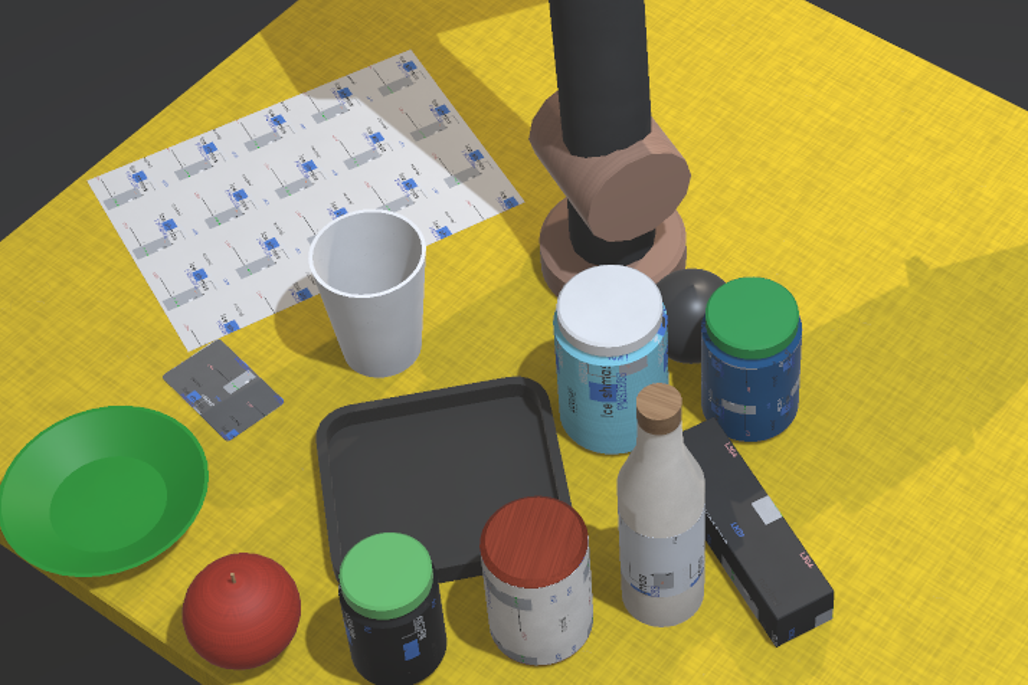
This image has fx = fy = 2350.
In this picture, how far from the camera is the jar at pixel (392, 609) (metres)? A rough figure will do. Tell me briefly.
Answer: Seen from the camera, the jar at pixel (392, 609) lies at a depth of 1.6 metres.
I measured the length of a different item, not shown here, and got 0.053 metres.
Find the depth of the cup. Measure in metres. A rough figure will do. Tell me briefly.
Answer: The range from the camera to the cup is 1.8 metres.
